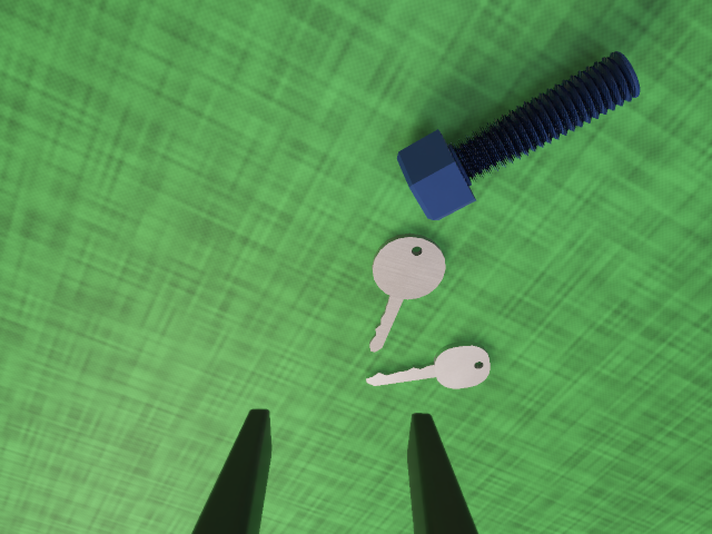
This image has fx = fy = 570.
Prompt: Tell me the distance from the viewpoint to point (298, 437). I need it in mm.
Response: 269

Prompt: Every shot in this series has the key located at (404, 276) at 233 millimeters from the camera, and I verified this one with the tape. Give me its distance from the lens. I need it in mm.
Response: 233

